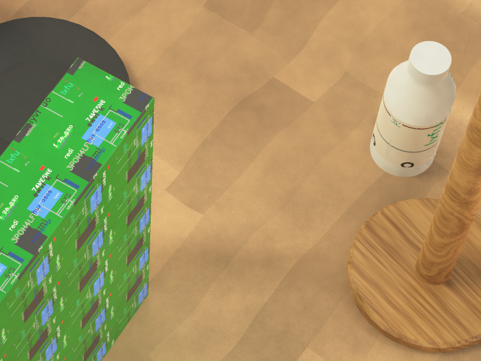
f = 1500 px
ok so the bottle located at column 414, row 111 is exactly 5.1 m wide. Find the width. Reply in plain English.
About 5.1 cm, going by the photo. Is 5.1 m a typo?
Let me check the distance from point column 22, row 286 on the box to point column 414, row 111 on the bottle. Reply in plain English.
39.1 cm or so.
